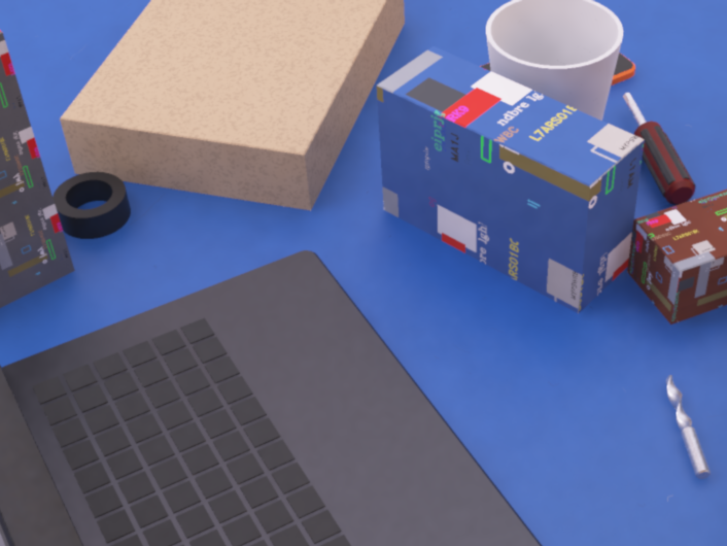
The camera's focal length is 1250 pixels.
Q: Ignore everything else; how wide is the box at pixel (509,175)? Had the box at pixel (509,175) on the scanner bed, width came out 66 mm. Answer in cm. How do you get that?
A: Actual span = 6.6 cm (your figure)
So the width is 6.6 cm.
